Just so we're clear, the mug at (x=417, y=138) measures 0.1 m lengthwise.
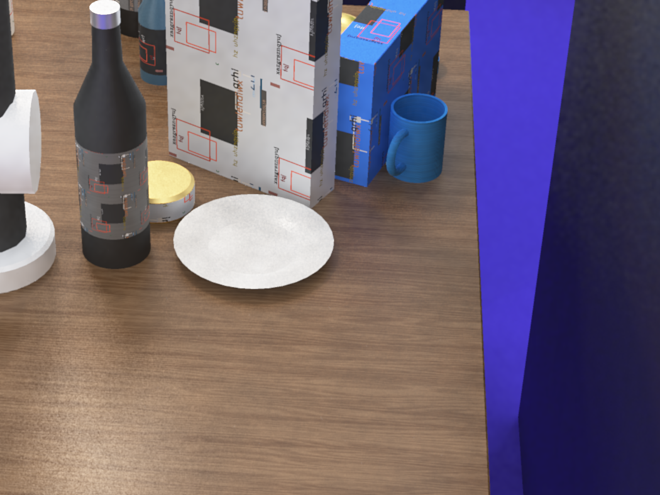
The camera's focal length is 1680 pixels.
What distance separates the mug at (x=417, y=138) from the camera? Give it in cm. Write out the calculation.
Physical span = 10.0 cm, as given
Endpoints: (412, 182), (420, 93)
Span in pixels = √((420 − 412)² + (182 − 93)²) = 89 px
Depth = focal length × physical span / span in pixels = 1680 × 10.0 / 89 = 188.8 cm
